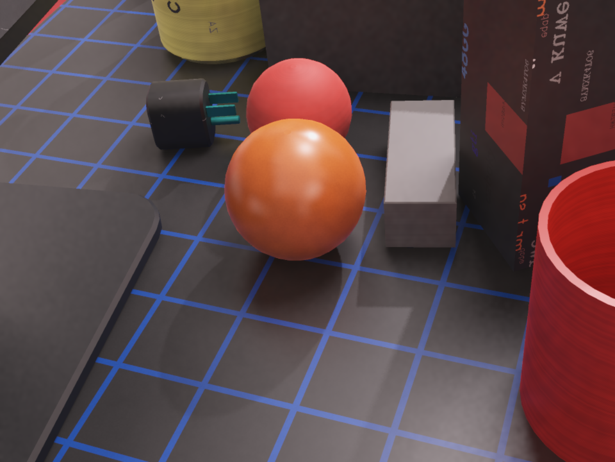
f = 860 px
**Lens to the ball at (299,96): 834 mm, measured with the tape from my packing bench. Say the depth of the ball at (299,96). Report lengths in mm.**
834

